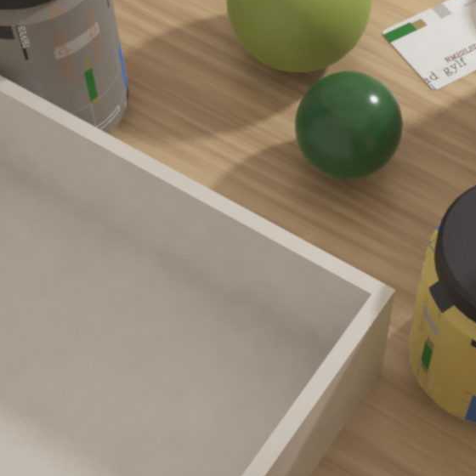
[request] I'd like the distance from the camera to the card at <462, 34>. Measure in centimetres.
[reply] 65
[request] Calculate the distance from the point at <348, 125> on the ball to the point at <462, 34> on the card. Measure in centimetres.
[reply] 14
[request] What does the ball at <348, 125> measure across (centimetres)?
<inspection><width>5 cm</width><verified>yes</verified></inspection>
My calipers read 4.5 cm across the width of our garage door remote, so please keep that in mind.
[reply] 5
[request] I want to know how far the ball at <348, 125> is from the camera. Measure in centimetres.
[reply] 50
